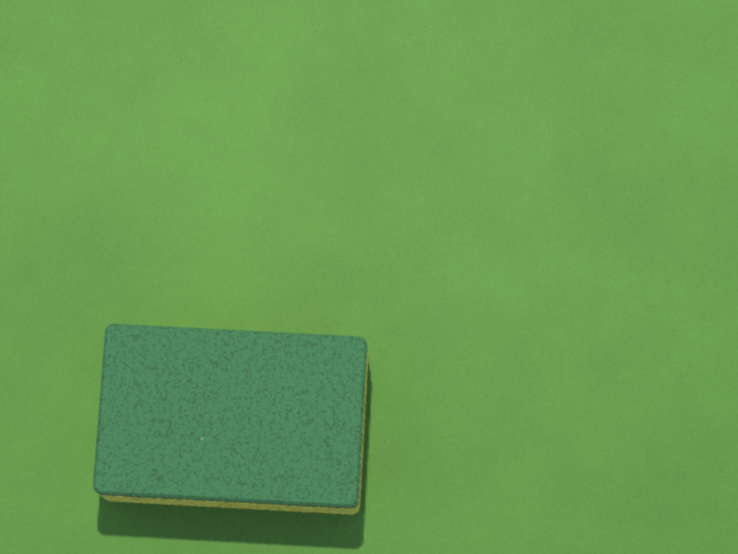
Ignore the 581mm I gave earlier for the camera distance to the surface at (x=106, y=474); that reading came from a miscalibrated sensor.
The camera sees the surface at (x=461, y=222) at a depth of 822mm.
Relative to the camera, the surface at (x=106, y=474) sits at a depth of 776mm.
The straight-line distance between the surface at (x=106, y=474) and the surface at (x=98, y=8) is 181mm.
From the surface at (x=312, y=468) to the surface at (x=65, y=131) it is 162mm.
